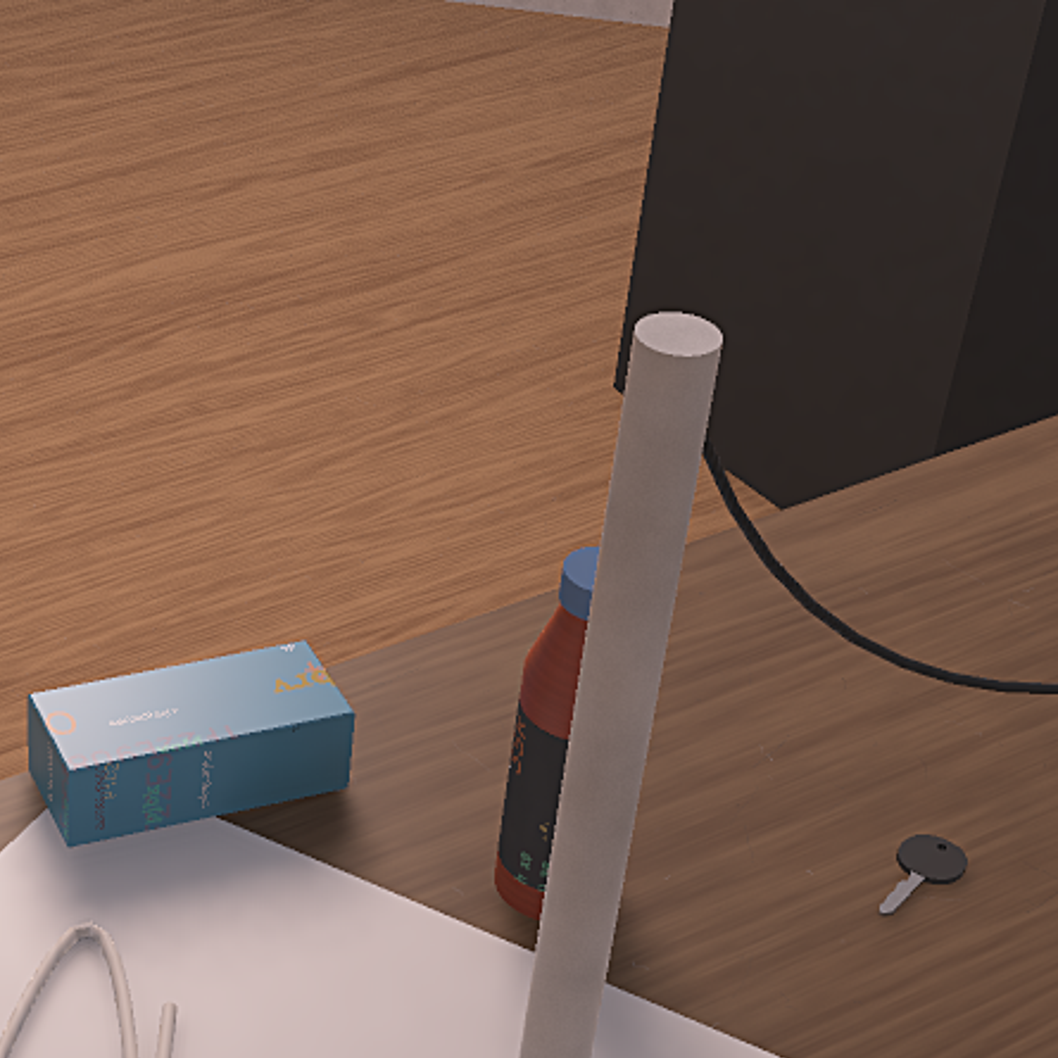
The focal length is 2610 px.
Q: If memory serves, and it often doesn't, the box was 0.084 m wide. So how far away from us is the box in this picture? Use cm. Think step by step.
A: Real size: about 6.3 cm
Opposite edges: (176, 667), (206, 816)
Size in pixels = sqrt((206 - 176)^2 + (816 - 667)^2) = 152 px
Distance = focal length * real size / size in pixels = 2610 * 6.3 / 152 = 108.2 cm
